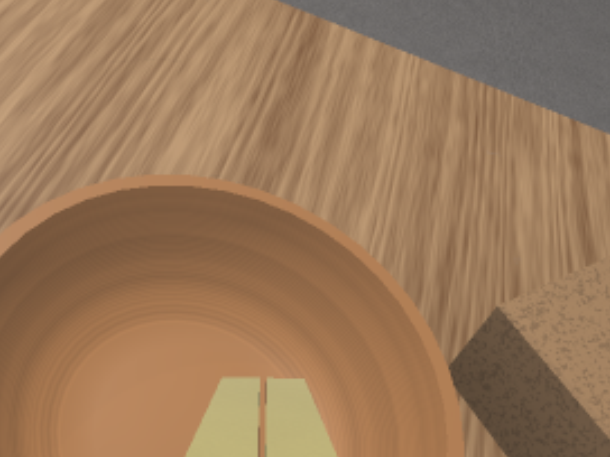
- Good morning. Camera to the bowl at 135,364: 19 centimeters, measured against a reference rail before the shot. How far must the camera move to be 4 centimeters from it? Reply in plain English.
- It works out to 15 centimeters.
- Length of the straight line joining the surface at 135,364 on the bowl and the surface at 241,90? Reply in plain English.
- 12.1 centimeters
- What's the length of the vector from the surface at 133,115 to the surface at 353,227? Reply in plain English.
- Straight line: 7.8 centimeters.
